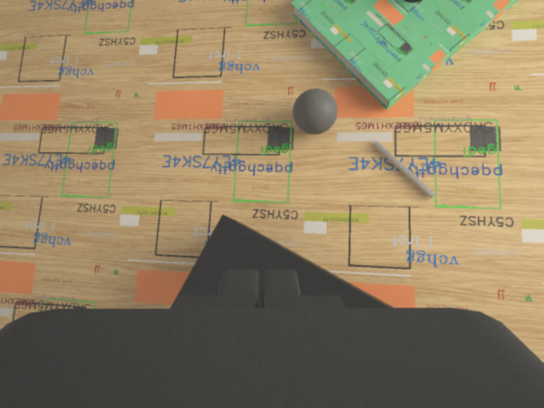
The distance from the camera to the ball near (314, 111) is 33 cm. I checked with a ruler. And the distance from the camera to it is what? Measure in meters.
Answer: 0.33
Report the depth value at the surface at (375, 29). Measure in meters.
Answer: 0.358
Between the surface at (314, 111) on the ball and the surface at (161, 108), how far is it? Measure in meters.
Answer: 0.176
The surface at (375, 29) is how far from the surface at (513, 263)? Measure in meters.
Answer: 0.255
